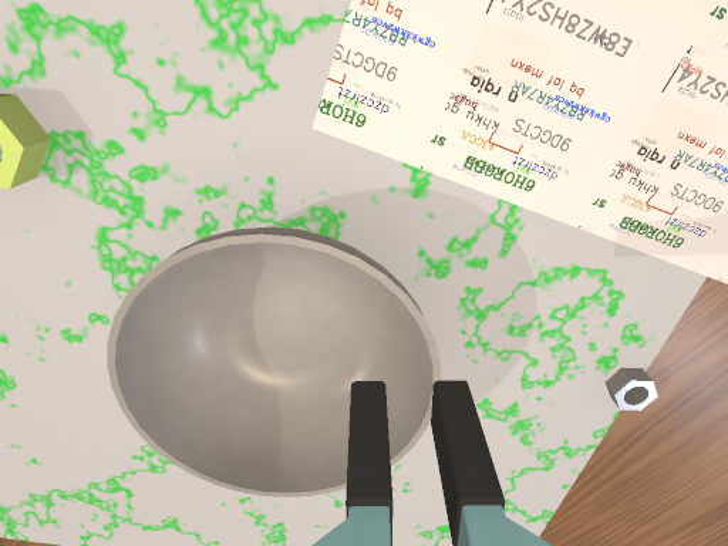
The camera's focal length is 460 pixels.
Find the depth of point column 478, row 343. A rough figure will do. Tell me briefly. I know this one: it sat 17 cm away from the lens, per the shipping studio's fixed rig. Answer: From what you told me, 17 cm.
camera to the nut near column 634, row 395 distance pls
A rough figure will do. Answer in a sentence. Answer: The camera is 18 cm from the nut near column 634, row 395.
